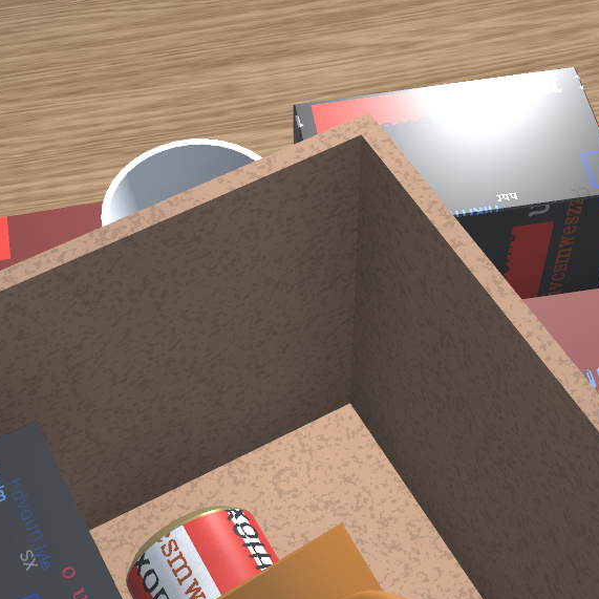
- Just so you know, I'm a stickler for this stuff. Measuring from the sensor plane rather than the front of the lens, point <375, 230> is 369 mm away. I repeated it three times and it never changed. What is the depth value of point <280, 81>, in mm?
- About 1311 mm.
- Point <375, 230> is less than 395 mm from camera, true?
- Yes.
